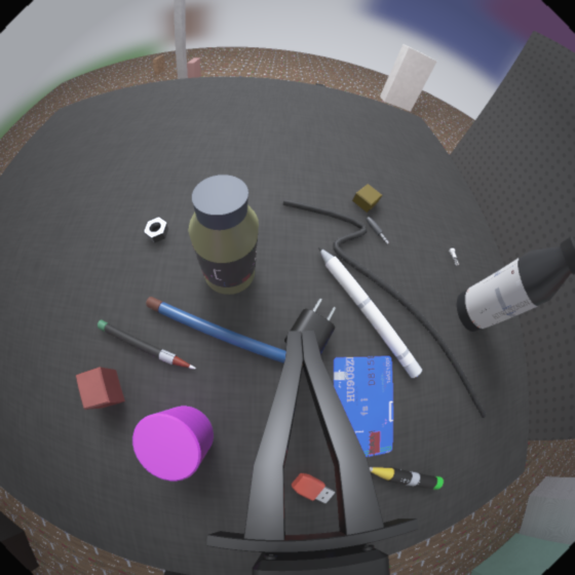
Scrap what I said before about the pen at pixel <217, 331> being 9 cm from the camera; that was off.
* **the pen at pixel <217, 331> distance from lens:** 17 cm
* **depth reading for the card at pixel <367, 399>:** 17 cm
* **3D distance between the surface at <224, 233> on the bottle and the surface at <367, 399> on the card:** 16 cm
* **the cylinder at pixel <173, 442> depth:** 10 cm
